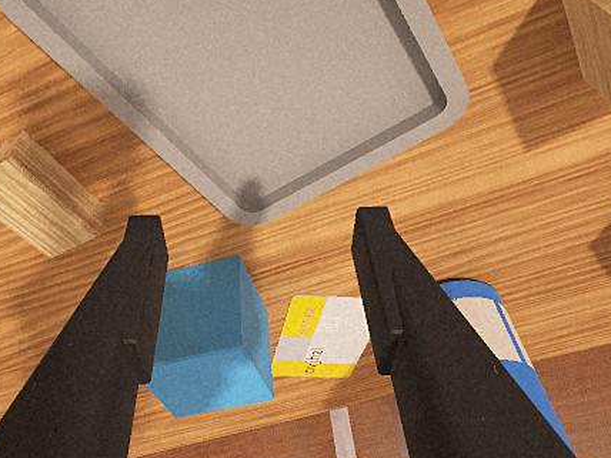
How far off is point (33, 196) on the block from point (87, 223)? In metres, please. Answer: I get 0.024 m.
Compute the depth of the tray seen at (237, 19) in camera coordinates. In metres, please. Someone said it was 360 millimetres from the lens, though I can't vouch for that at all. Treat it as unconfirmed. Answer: 0.159 m or so.
